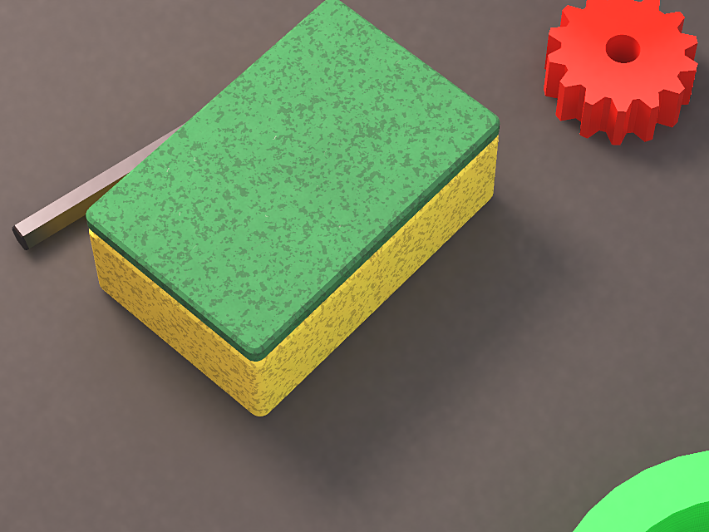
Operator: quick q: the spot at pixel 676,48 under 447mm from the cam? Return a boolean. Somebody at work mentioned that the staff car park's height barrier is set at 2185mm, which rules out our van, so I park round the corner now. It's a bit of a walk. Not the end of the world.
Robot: False
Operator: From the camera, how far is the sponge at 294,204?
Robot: 569mm
